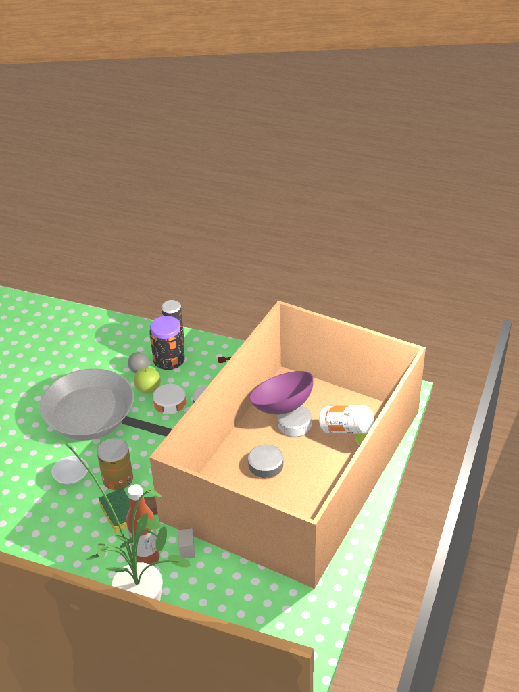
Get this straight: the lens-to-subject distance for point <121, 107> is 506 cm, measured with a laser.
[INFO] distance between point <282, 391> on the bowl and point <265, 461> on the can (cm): 23
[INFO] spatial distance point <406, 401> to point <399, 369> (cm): 11
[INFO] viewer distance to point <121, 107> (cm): 506
